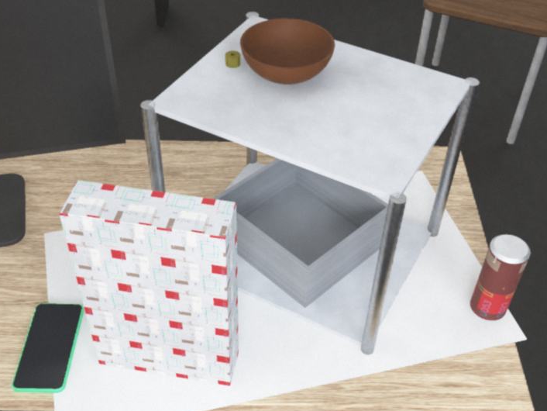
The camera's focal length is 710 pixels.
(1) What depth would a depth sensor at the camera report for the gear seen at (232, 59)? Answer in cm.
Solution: It's roughly 96.5 cm from the lens.
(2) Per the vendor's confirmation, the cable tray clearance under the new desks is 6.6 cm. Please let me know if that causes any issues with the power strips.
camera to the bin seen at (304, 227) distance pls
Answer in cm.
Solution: Looks like 115.1 cm.
